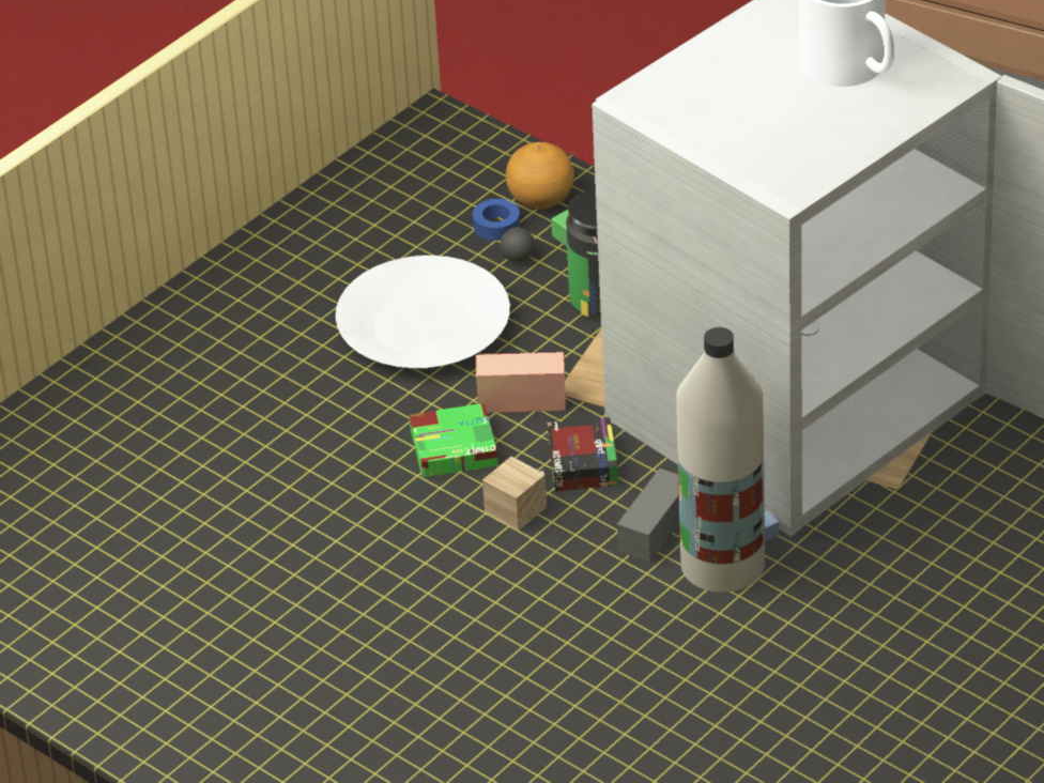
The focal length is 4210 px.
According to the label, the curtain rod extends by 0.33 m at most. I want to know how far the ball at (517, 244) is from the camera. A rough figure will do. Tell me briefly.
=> Looks like 4.8 m.
